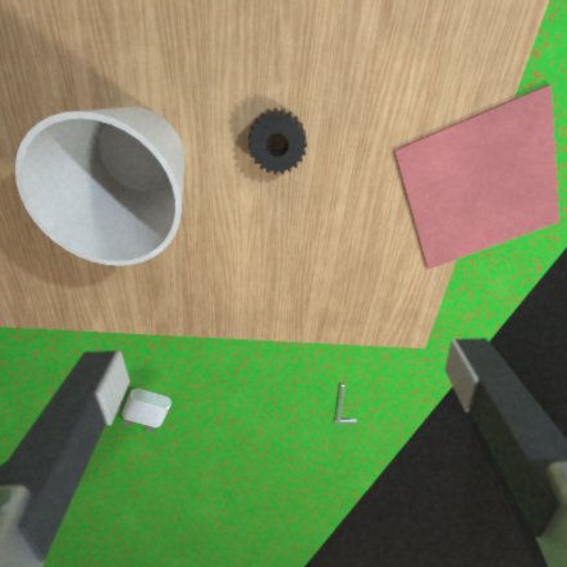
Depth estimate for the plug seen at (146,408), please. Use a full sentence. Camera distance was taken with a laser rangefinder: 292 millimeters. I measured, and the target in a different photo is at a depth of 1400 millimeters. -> The camera is separated from the plug seen at (146,408) by 292 millimeters.
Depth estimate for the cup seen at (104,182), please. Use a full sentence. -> Relative to the camera, the cup seen at (104,182) sits at a depth of 207 millimeters.
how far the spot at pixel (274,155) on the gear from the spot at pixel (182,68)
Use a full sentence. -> From the spot at pixel (274,155) on the gear to the spot at pixel (182,68) it is 53 millimeters.
